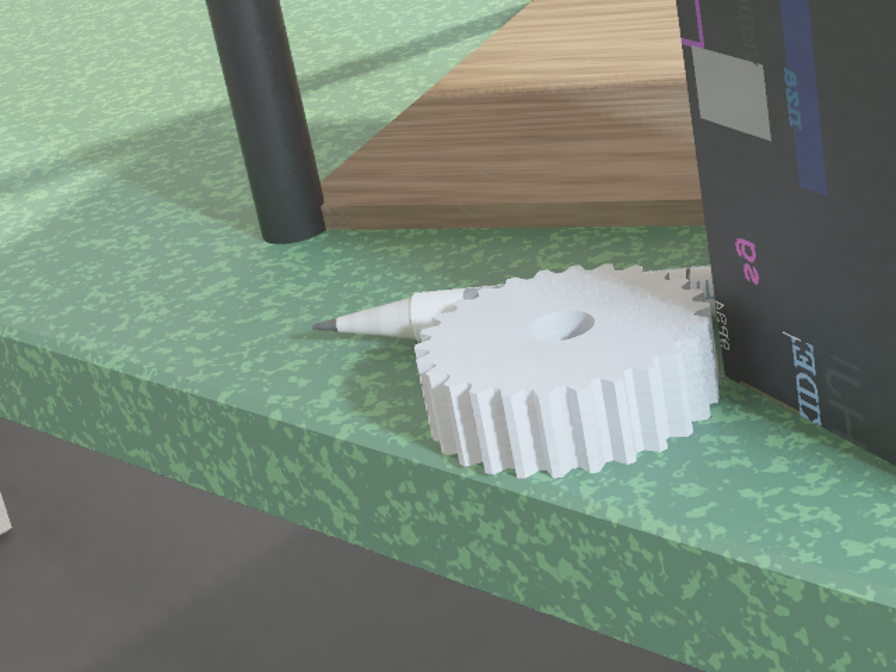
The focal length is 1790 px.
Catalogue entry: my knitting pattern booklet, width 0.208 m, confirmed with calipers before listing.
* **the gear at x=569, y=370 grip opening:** 0.055 m
